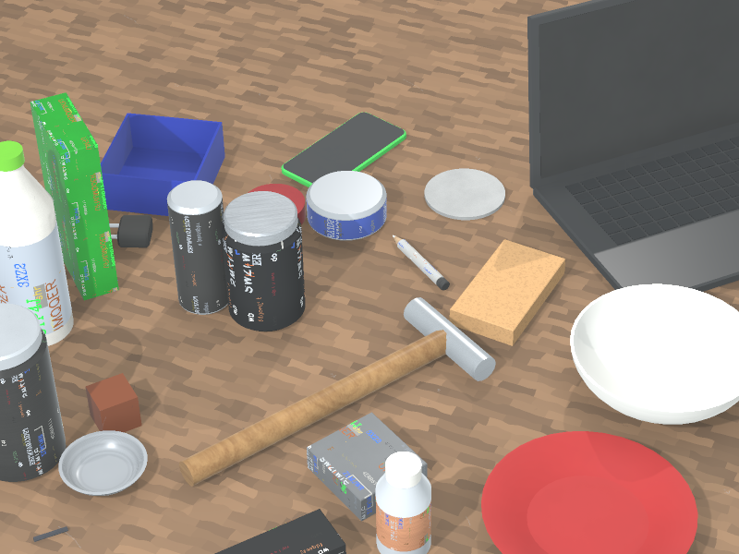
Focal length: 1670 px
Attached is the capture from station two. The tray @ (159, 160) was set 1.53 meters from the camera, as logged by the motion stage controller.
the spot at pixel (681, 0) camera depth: 1.44 meters
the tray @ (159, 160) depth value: 1.53 meters
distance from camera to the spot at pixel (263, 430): 1.24 meters
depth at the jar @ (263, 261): 1.3 meters
